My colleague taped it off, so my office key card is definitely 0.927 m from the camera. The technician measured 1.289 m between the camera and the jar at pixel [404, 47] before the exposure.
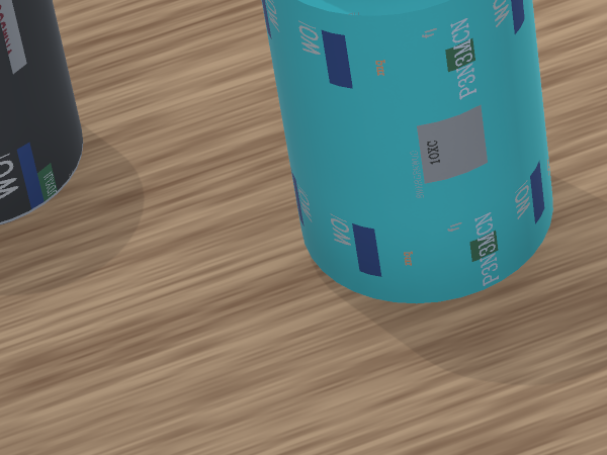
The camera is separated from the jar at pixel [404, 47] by 1.289 m.
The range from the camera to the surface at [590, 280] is 1.394 m.
